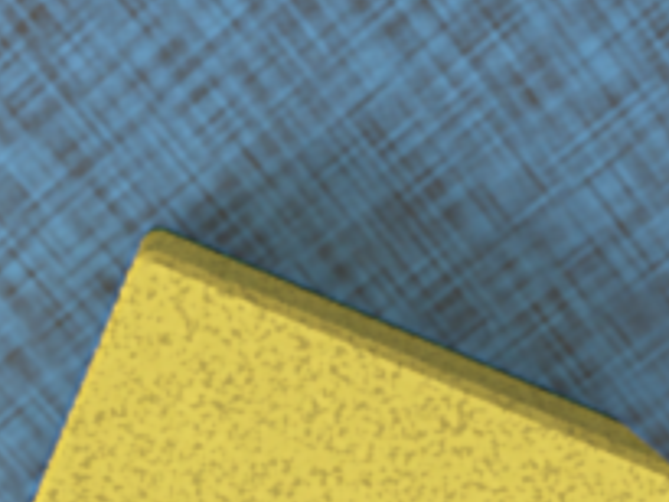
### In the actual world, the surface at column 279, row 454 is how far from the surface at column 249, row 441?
0.6 centimeters

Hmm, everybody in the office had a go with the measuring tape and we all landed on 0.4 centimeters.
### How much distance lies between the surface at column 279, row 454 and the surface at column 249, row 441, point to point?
0.4 centimeters

